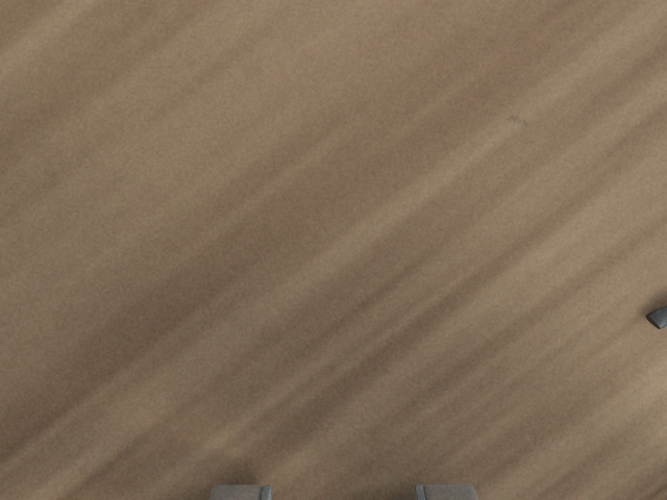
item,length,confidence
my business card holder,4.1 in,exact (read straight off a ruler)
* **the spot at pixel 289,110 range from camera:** 3 in
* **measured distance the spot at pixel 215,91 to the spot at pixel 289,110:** 0.4 in
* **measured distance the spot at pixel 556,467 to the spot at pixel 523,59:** 3.2 in
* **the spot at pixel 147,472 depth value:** 3.5 in
